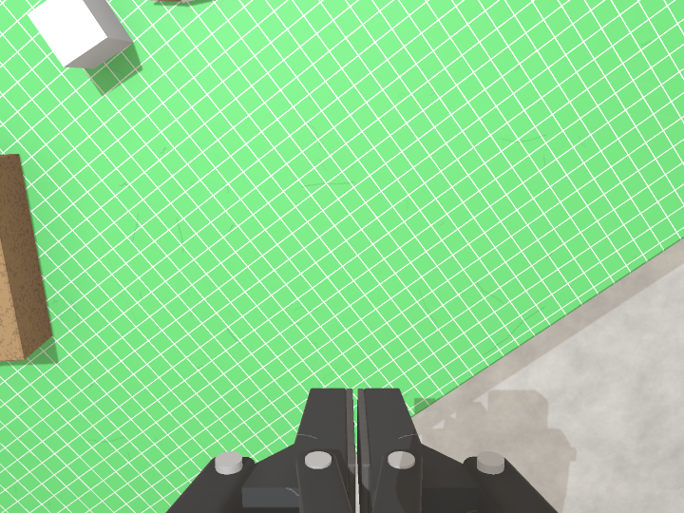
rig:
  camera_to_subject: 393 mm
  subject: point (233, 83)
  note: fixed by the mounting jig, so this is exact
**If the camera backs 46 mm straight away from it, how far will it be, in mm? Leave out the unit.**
439

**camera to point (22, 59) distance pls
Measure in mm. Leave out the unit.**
389

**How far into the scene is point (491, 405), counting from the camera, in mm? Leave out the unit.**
1294

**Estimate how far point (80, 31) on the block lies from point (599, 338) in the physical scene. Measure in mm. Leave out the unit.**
1165

